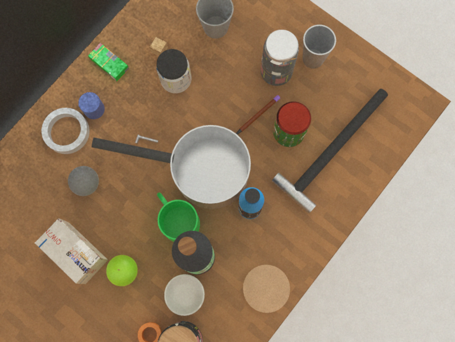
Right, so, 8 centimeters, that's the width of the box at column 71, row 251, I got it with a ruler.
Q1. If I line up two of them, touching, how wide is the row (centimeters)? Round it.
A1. 16 centimeters

